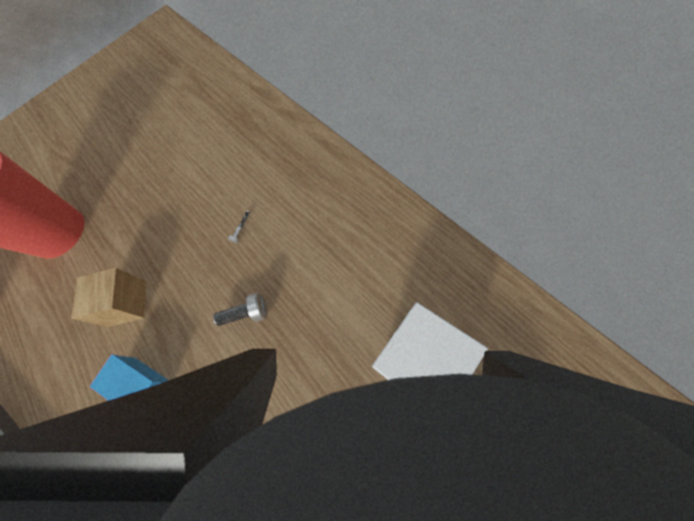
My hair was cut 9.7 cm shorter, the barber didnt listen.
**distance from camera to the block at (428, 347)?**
Roughly 20 cm.

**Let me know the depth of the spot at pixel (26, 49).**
Roughly 46.1 cm.

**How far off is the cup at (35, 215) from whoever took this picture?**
Roughly 29.8 cm.

